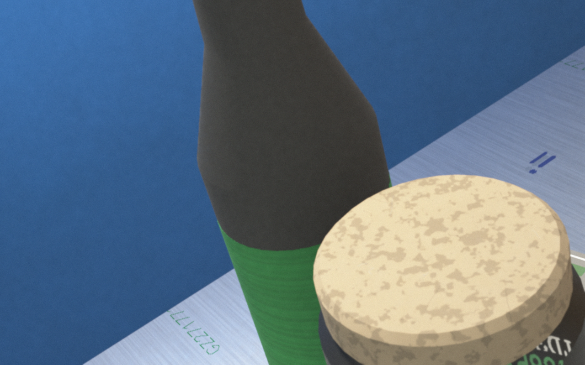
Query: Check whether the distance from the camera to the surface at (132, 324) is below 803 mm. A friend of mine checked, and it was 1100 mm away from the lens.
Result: no
